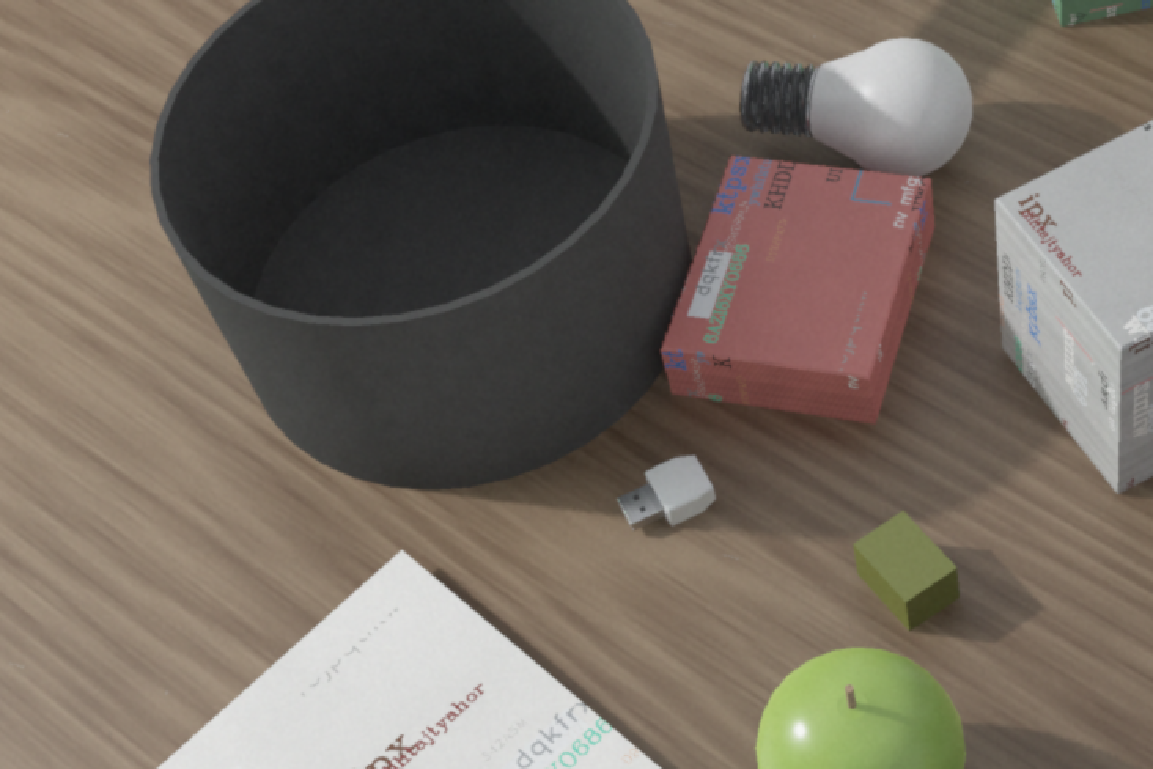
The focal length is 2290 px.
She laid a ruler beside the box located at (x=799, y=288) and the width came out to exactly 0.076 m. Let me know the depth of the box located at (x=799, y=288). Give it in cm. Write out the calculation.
Physical size ≈ 7.6 cm (from the question)
Edges: (689, 269), (911, 302)
Size in pixels = √((911 − 689)² + (302 − 269)²) = 224 px
Depth = focal length × physical size ÷ size in pixels = 2290 × 7.6 ÷ 224 = 77.7 cm
